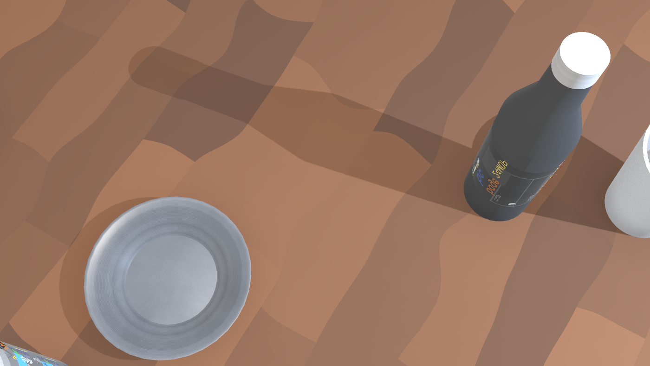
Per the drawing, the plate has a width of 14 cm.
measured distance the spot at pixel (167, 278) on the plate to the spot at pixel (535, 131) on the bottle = 32.7 cm
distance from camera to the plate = 58.9 cm
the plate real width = 14 cm
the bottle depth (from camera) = 46.6 cm
